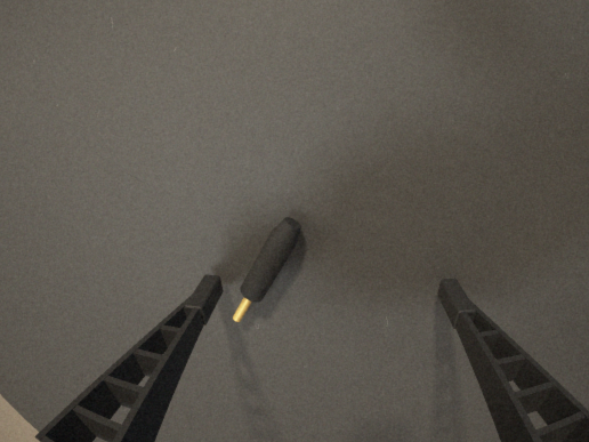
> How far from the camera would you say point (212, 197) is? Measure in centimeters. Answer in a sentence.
The depth of point (212, 197) is 11.8 cm.
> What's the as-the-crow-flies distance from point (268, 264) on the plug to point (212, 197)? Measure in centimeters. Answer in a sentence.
A straight line from point (268, 264) on the plug to point (212, 197) would be 3.5 cm long.
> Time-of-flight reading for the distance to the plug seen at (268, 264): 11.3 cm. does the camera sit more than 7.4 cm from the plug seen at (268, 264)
Yes
